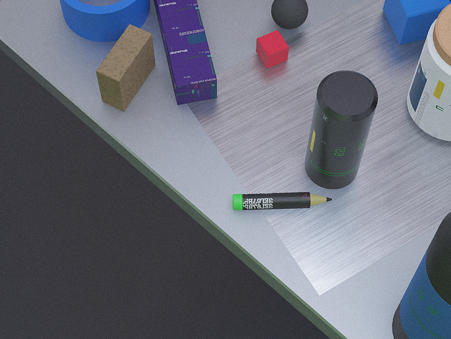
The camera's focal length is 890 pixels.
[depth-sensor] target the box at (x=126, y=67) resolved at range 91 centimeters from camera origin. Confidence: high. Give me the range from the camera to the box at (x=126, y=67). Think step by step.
Depth ≈ 91.0 cm, as given
No estimate is needed, so the answer is 91.0 cm.
